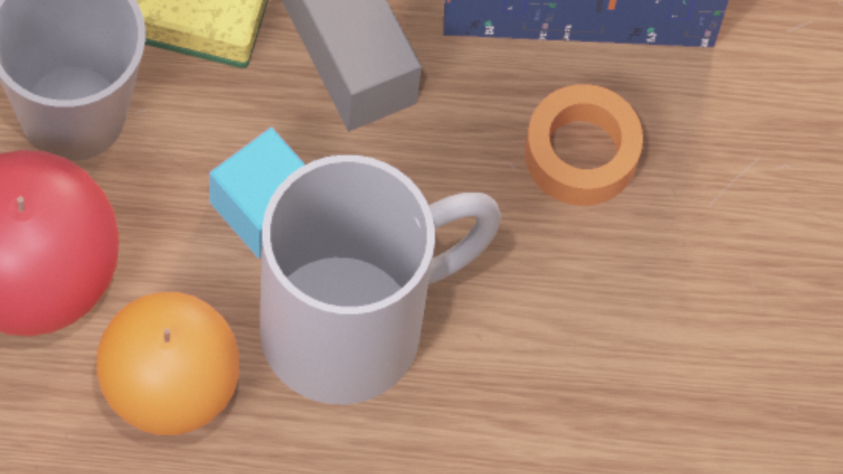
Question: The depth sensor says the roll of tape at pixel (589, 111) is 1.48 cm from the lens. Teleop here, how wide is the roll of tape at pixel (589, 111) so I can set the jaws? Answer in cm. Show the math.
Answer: 1.48 cm can't be right, so I'll go by the picture.
Distance from the camera ≈ 148.5 cm
Edge pixels: (527, 131), (637, 158)
Apparent span = √((637 - 527)² + (158 - 131)²) = 113 px
Focal length ≈ 3390 px
Real span = distance from the camera × apparent span / focal length = 148.5 × 113 / 3390 = 5.0 cm
